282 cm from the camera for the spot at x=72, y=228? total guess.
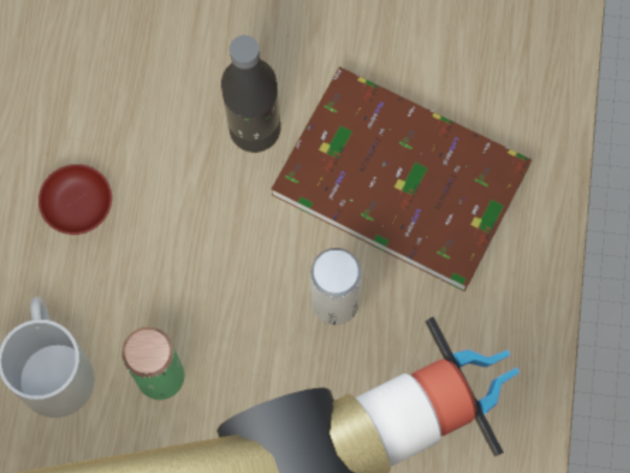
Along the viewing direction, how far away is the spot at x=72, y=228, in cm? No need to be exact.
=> The depth is 178 cm.
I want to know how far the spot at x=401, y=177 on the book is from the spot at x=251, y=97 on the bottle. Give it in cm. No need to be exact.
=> 22 cm or so.
